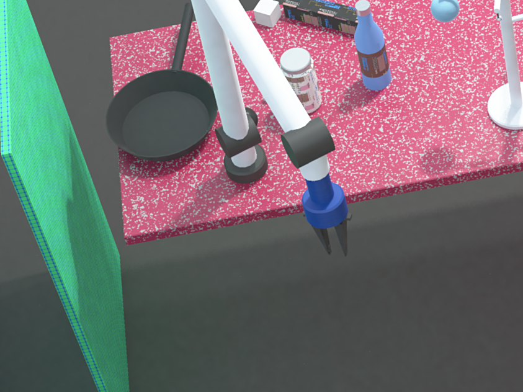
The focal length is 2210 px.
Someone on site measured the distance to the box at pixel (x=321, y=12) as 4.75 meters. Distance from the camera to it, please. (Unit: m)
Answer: 4.75 meters.
